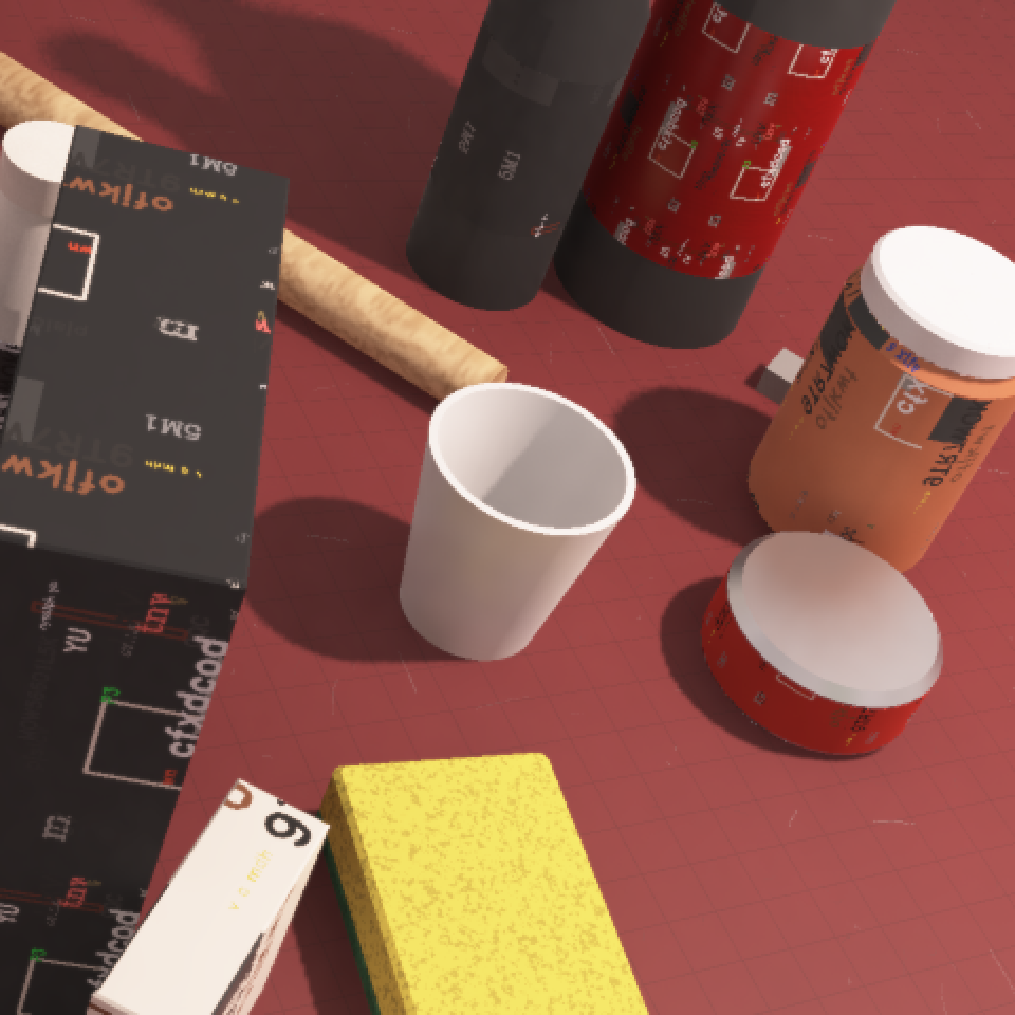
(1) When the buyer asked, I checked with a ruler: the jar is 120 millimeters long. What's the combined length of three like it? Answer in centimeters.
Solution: 36 cm
